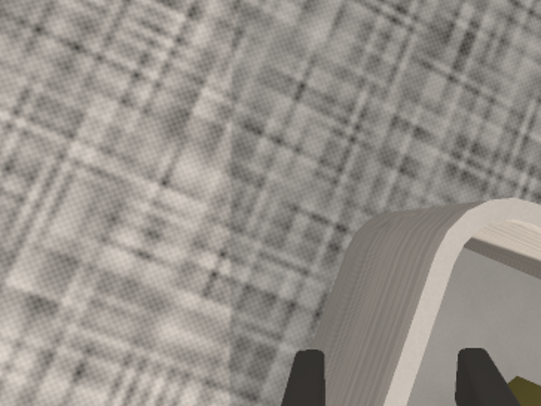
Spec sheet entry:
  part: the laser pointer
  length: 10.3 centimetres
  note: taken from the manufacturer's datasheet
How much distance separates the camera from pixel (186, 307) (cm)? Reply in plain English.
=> The range from the camera to pixel (186, 307) is 17.7 centimetres.
